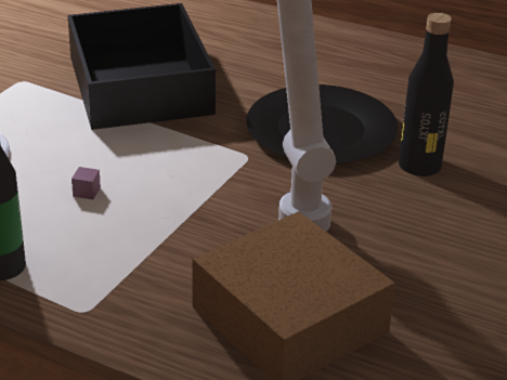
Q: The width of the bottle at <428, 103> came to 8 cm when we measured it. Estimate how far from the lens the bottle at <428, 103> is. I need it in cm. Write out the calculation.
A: Physical size = 8.0 cm (given)
Edge pixels: (408, 91), (450, 97)
Size in the image = √((450 − 408)² + (97 − 91)²) = 42 px
Focal length ≈ 1100 px
Distance from the camera = focal length × physical size ÷ size in the image = 1100 × 8.0 ÷ 42 = 209.5 cm
